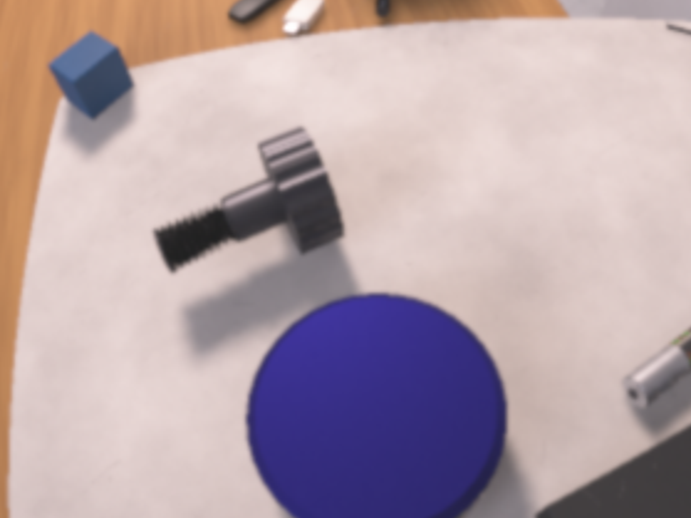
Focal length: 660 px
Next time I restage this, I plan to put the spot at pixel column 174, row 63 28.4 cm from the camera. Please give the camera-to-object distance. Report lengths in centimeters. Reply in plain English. Approximately 34.5 cm.
